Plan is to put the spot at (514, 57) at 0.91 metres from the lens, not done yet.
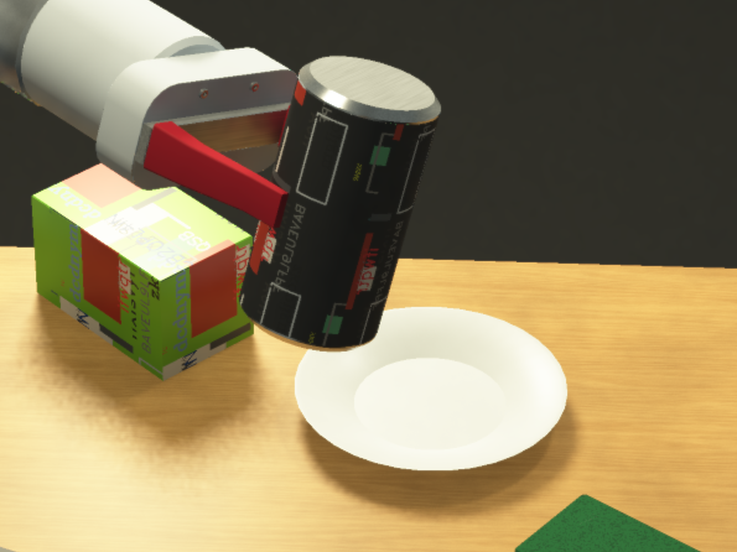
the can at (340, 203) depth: 1.48 metres
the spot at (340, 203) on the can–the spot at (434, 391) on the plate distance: 0.42 metres
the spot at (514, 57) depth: 3.38 metres
